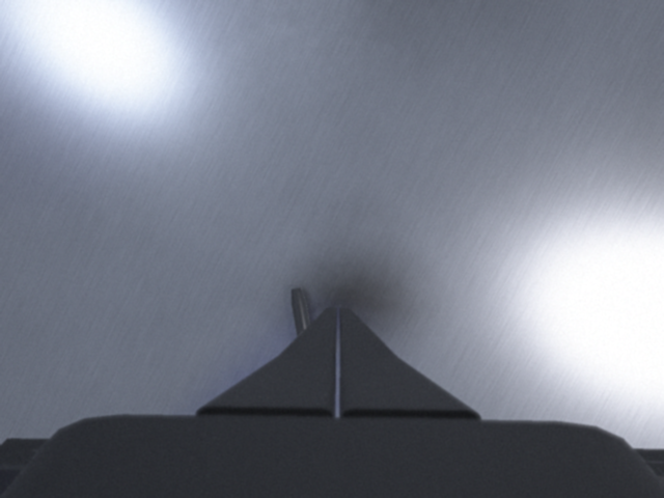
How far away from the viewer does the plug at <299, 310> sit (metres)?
0.183
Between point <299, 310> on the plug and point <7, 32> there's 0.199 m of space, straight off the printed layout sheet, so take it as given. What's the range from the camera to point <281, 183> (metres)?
0.181
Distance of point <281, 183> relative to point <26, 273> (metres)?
0.137
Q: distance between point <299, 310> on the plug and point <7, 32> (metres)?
0.199
